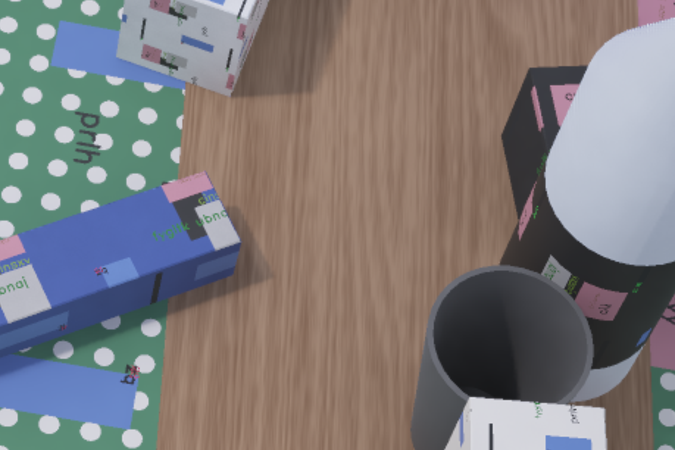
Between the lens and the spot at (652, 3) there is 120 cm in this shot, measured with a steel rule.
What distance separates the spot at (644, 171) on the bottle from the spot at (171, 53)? Approx. 28.3 cm
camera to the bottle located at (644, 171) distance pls Approx. 91.9 cm
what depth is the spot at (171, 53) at Approx. 111.9 cm
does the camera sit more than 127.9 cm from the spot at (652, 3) No
